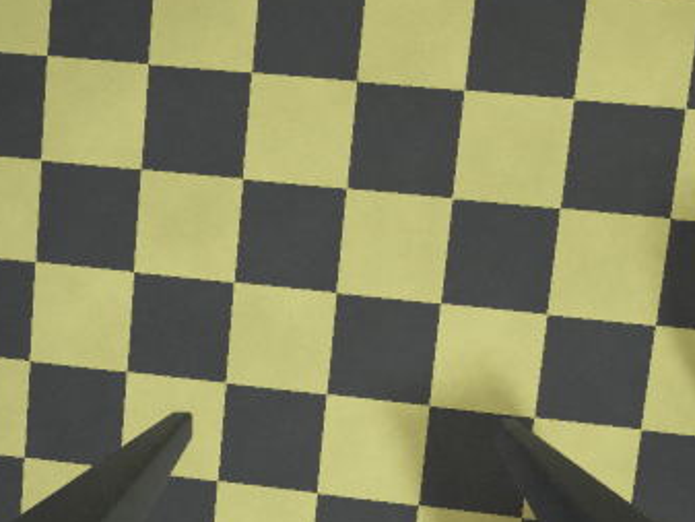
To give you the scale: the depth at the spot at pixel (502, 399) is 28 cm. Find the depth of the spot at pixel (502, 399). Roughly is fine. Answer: 28 cm
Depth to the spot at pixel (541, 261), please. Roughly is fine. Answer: roughly 28 cm
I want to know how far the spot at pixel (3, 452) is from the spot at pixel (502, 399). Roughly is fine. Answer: roughly 25 cm
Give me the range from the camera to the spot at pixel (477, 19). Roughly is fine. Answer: roughly 27 cm
